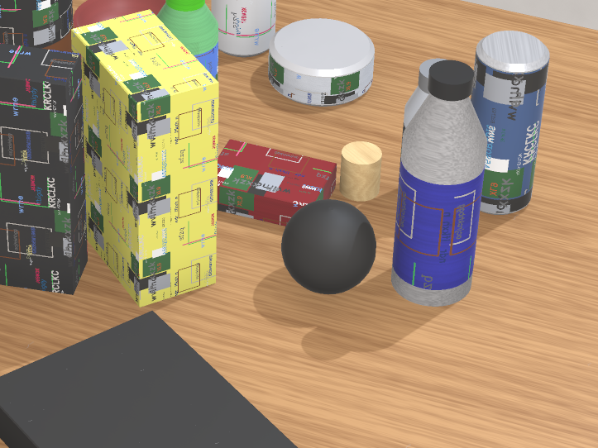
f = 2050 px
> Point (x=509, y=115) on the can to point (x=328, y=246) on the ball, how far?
0.17 metres
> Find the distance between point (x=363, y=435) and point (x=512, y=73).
0.29 metres
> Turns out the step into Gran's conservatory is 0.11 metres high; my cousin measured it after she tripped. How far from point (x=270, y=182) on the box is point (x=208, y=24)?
0.14 metres
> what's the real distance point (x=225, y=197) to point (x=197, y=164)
0.13 metres
